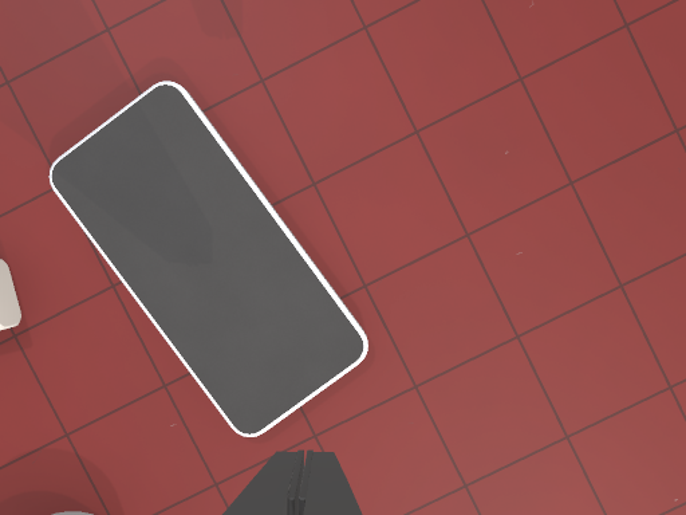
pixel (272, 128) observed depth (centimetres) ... 24
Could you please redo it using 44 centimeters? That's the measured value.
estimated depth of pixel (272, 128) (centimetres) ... 44
